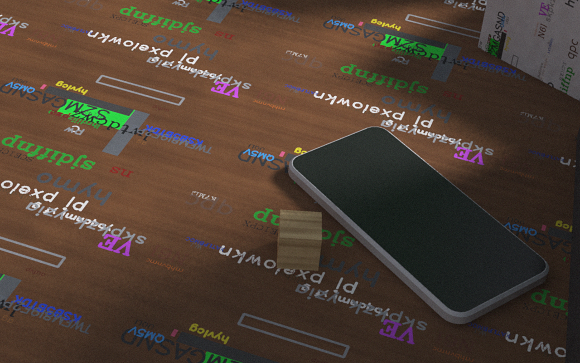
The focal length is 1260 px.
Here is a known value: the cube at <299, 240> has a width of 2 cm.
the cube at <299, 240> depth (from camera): 57.8 cm
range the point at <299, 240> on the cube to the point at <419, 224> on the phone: 6.7 cm
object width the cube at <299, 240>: 2 cm
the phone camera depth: 61 cm
